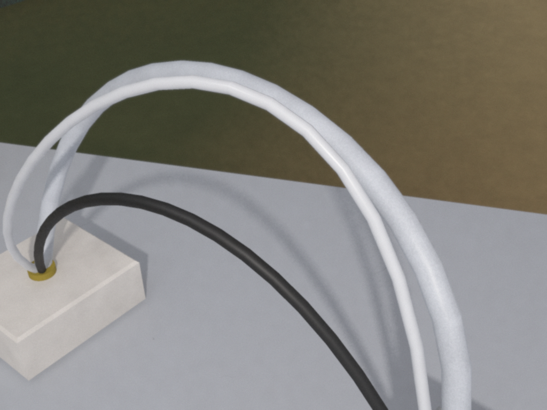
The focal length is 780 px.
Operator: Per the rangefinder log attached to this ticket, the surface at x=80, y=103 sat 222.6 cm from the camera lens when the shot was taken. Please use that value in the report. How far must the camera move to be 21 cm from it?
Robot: 201.6 cm
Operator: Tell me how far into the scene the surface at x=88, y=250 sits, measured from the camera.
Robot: ~48.2 cm
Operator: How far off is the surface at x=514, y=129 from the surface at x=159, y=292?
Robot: ~168.9 cm
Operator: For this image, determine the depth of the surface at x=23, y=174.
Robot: ~35.8 cm
